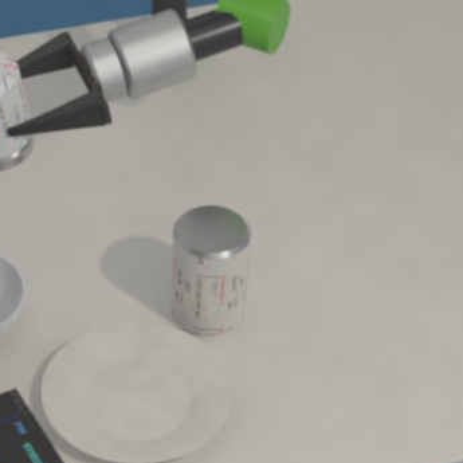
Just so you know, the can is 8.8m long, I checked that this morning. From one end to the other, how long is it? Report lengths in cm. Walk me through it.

8.8m can't be right, so I'll go by the picture.
Depth ≈ 171.2 cm
Edges: (207, 335), (212, 206)
Size in pixels = √((212 - 207)² + (335 - 206)²) = 129 px
Focal length ≈ 1790 px
Actual size = depth × size in pixels / focal length = 171.2 × 129 / 1790 = 12.3 cm
